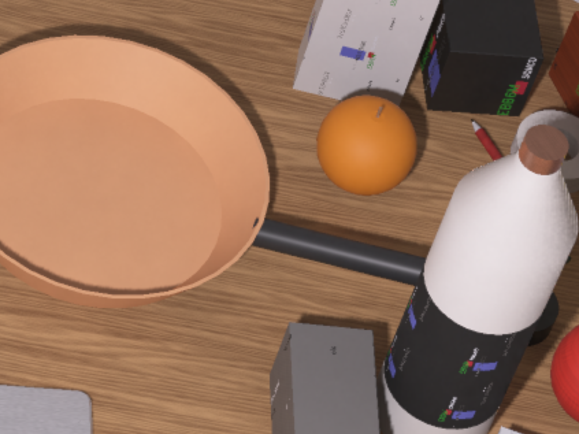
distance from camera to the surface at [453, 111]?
~3.04 m
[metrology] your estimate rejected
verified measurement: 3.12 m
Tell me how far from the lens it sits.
3.12 m
